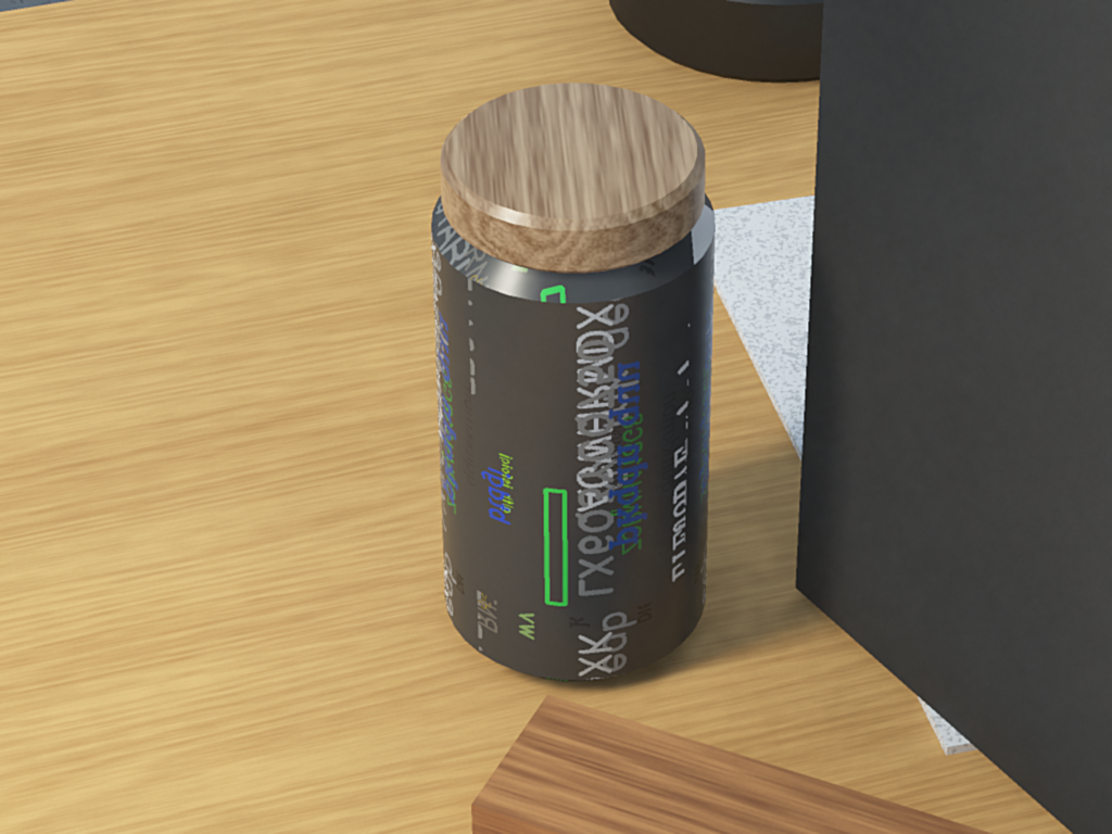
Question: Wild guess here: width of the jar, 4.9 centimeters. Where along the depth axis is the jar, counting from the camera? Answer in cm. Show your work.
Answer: Physical size ≈ 6.5 cm
Endpoints: (437, 382), (710, 382)
Size in pixels = 710 - 437 = 273 px
Focal length ≈ 3280 px
Depth = focal length * physical size / size in pixels = 3280 * 6.5 / 273 = 78.1 cm
